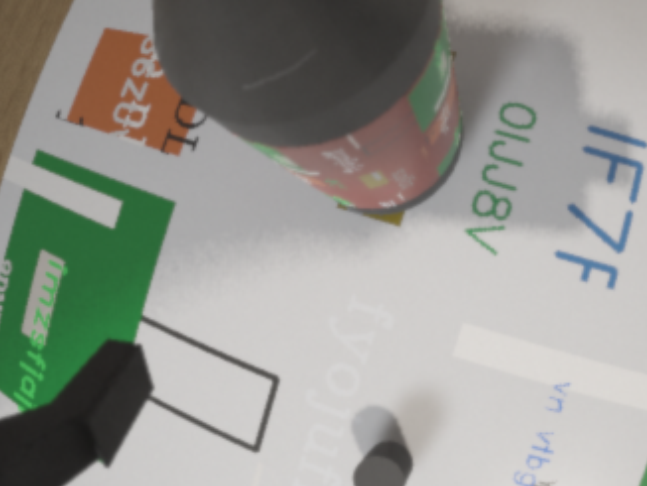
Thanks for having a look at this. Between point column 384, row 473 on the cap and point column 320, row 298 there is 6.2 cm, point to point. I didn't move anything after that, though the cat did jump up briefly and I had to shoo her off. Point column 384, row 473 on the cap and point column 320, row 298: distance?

6.2 cm.

